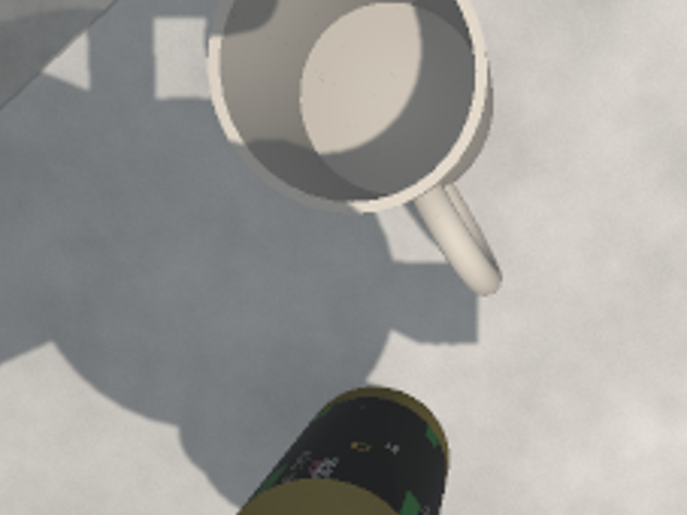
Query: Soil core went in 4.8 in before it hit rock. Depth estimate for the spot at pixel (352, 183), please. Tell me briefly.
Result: The camera is 11.6 in from the spot at pixel (352, 183).
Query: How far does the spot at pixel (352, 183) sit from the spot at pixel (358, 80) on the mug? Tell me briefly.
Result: It's about 1.4 in.
